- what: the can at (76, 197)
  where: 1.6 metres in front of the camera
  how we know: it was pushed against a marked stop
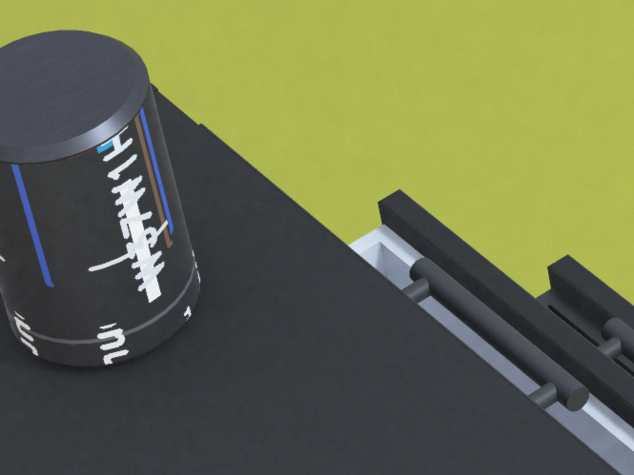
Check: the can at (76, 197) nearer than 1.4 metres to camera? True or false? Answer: false
